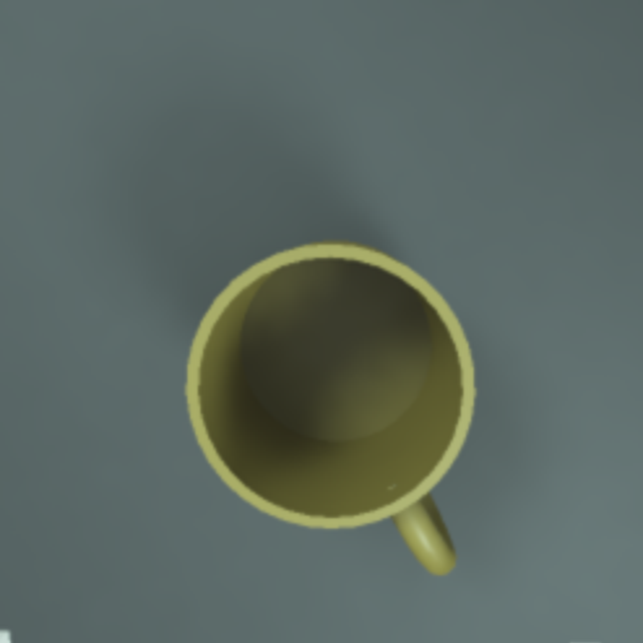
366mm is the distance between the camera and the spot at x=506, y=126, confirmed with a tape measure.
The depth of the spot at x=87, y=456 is 390mm.
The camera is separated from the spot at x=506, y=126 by 366mm.
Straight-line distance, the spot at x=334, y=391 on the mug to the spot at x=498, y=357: 82mm.
